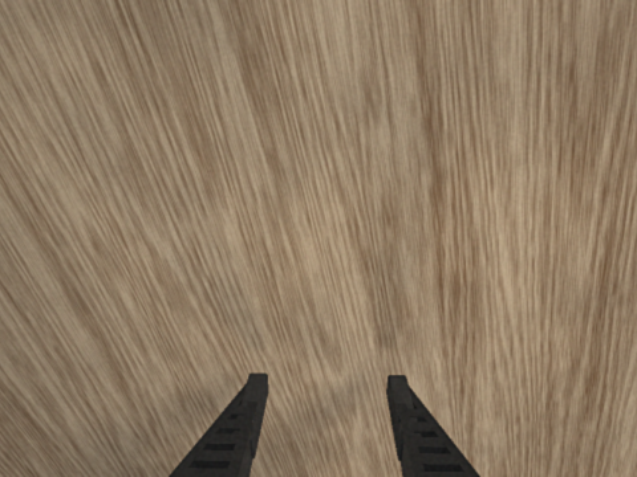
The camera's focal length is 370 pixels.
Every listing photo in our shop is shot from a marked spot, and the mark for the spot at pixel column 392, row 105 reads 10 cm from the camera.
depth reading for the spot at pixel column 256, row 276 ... 12.2 cm
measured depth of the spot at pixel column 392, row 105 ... 10 cm
